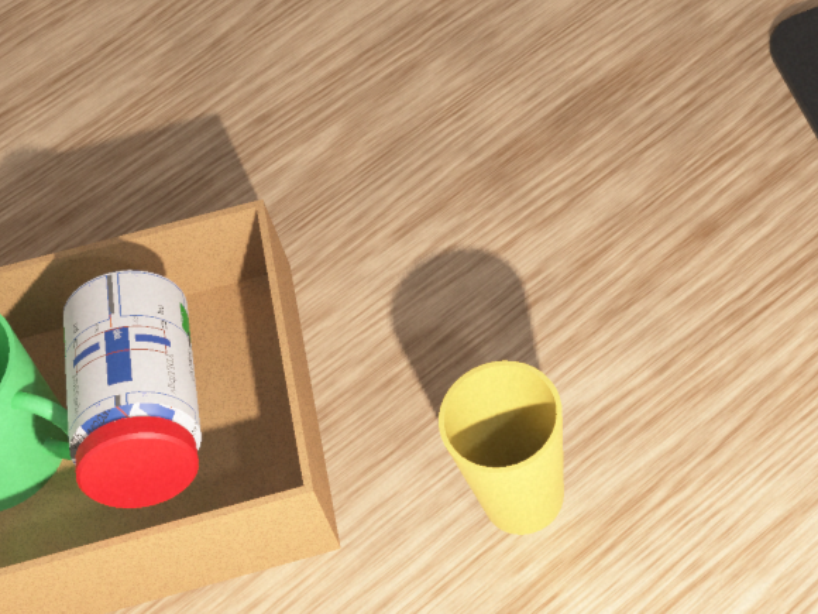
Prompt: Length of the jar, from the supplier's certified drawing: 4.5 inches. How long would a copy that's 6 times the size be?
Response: 27 inches

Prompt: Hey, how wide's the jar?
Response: 2.4 inches

